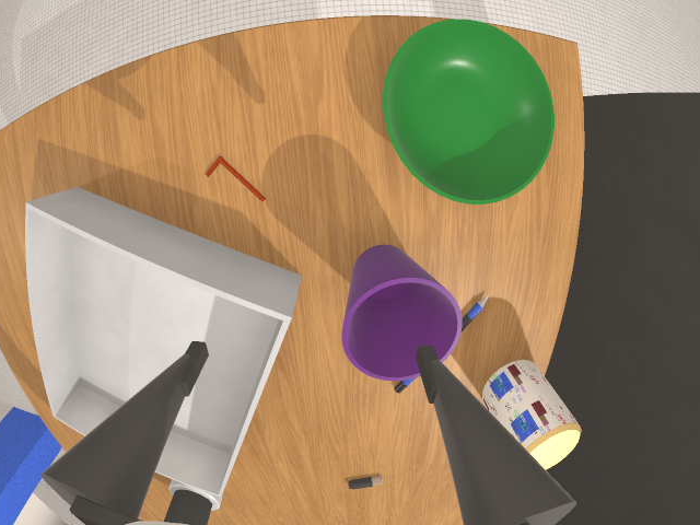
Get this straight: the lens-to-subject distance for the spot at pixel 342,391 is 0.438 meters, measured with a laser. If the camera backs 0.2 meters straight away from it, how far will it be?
That comes to 0.638 meters.
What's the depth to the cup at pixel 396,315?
0.35 meters.
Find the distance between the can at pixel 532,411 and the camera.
That's 0.34 meters.
